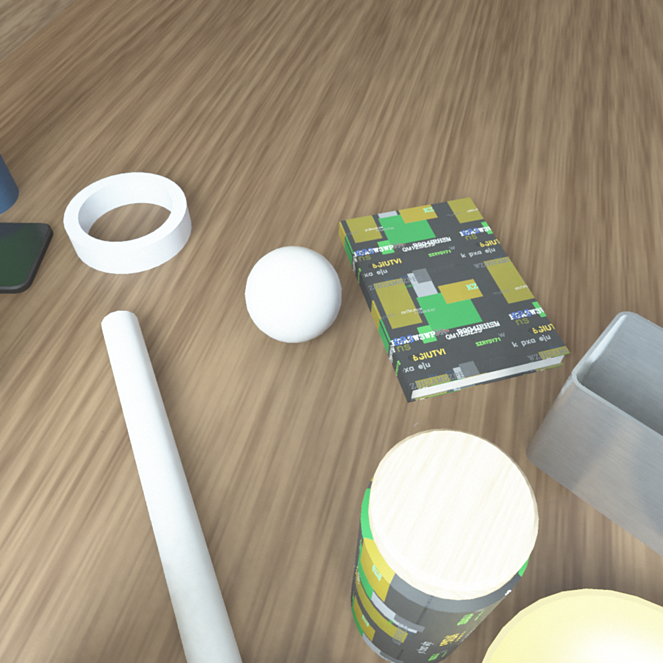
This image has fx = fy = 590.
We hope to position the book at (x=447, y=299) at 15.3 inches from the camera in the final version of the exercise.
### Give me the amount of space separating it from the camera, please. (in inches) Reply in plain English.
I'd say 17 inches.

